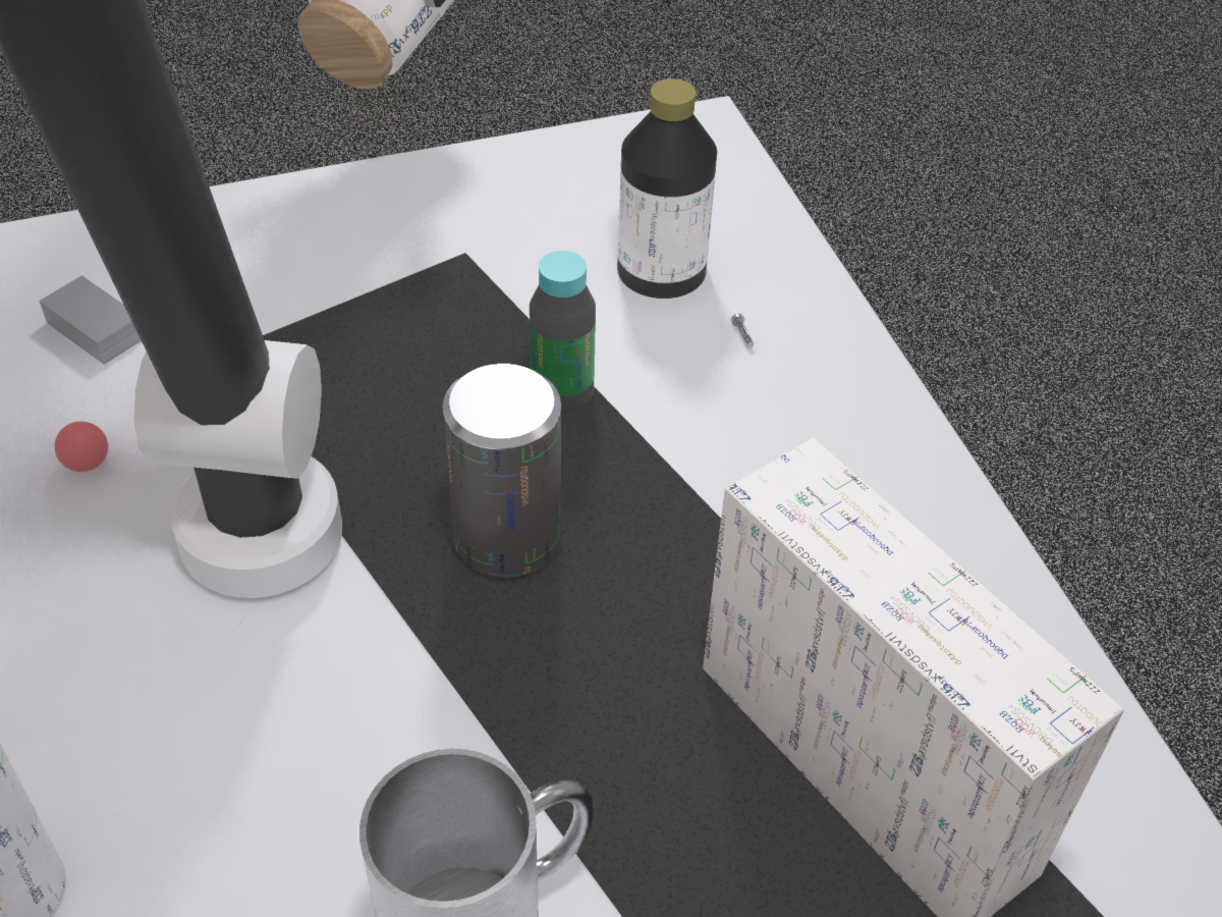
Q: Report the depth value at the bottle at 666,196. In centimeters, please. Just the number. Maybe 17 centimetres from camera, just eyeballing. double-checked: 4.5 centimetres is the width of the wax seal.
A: 100.7
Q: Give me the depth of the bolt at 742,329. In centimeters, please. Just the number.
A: 104.4
